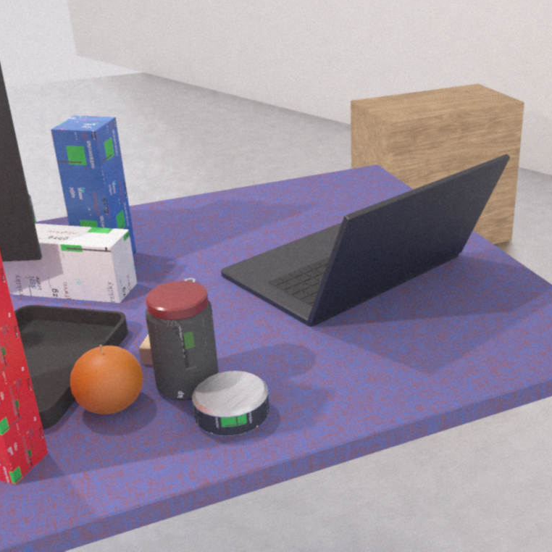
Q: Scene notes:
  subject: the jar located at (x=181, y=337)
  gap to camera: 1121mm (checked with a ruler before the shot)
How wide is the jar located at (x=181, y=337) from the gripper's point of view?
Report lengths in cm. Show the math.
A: Distance ≈ 112.1 cm, as given
Endpoints: (150, 345), (214, 335)
Apparent size = √((214 - 150)² + (345 - 335)²) = 65 px
Focal length ≈ 790 px
Real size = distance · apparent size / focal length = 112.1 · 65 / 790 = 9.2 cm
